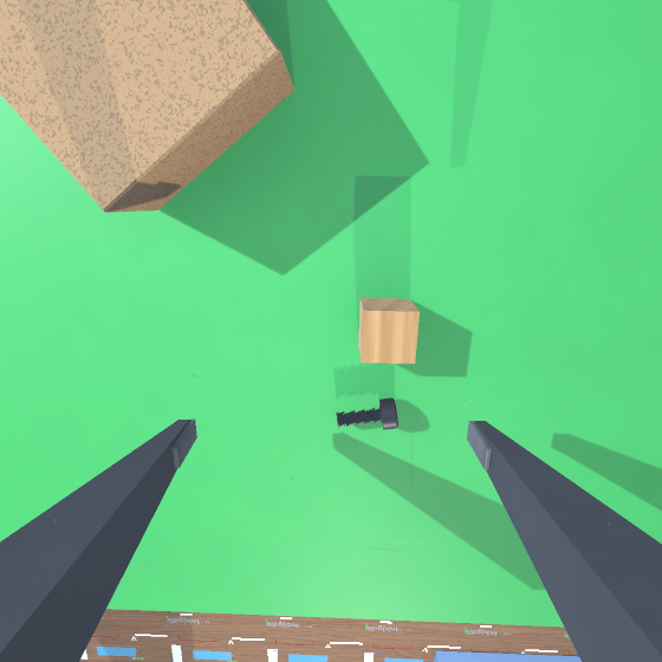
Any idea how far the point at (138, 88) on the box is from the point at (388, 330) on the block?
12.2 cm.
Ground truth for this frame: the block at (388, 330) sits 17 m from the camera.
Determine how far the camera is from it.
17 m can't be right. It looks like about 17 cm.
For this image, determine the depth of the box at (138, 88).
12.5 cm.
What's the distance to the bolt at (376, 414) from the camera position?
19.8 cm.
